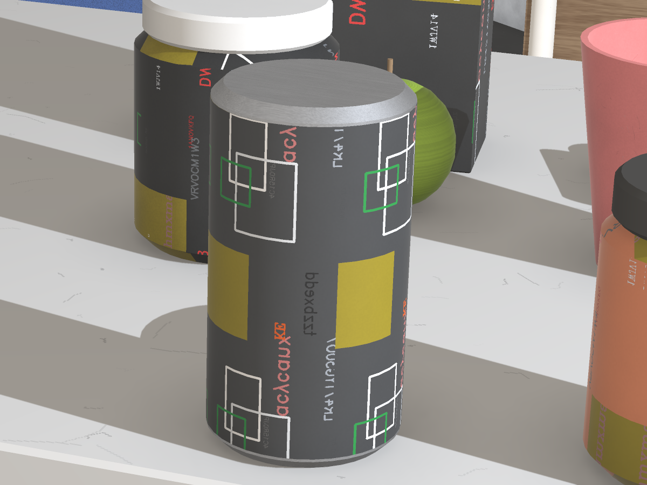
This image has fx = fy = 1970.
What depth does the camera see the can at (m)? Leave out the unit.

0.611

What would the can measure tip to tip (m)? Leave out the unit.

0.134

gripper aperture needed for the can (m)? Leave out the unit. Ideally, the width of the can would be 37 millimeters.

0.065

